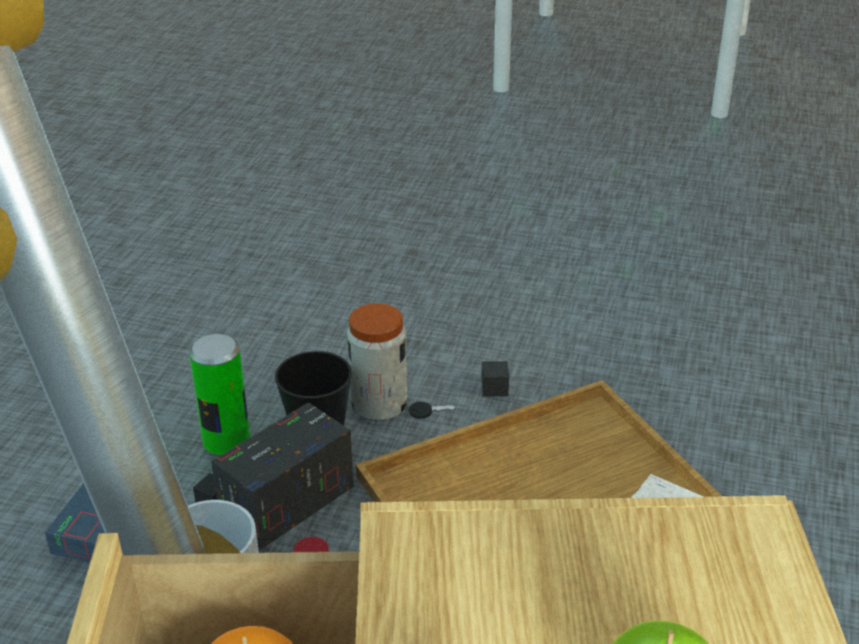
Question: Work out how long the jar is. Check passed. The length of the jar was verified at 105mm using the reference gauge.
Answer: 105mm

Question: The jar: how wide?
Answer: 49mm

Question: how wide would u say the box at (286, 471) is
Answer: 106mm

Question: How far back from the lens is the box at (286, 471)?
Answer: 924mm

